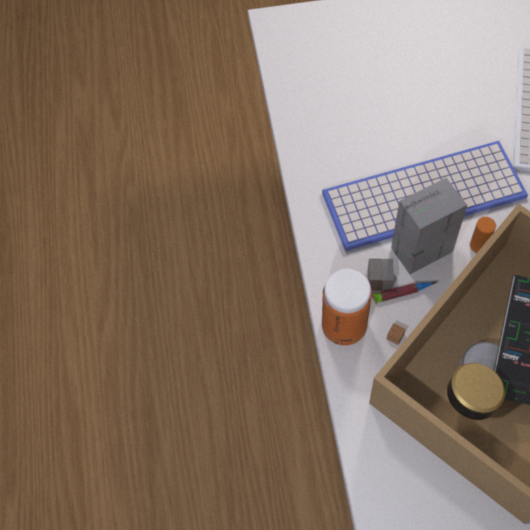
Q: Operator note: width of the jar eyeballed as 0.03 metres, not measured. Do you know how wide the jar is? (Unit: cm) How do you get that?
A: Depth ≈ 134.5 cm
Edge pixels: (322, 306), (369, 308)
Size in the image = √((369 − 322)² + (308 − 306)²) = 47 px
Focal length ≈ 860 px
Physical size = depth × size in the image / focal length = 134.5 × 47 / 860 = 7.4 cm
